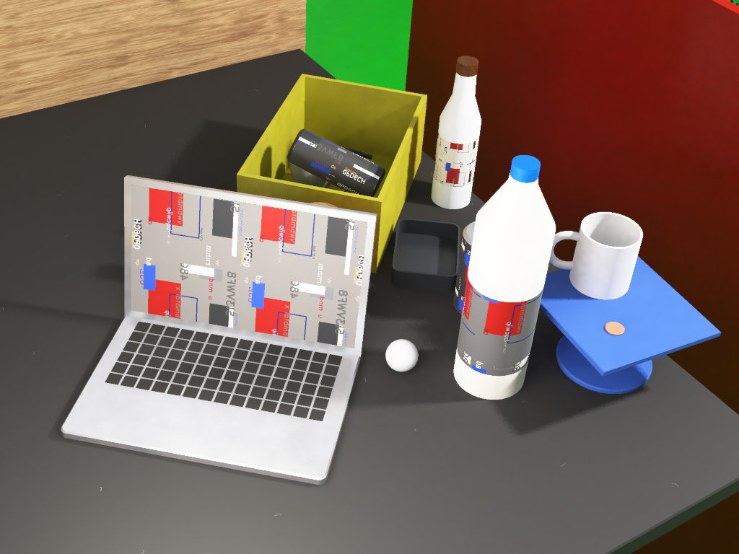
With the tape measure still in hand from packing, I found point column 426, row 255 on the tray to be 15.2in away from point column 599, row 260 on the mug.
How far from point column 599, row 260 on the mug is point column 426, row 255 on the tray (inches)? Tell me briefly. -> 15.2in
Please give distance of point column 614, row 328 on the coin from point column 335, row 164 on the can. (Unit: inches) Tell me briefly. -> It comes to 23in.
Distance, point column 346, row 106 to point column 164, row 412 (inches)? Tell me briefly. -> It comes to 32.2in.
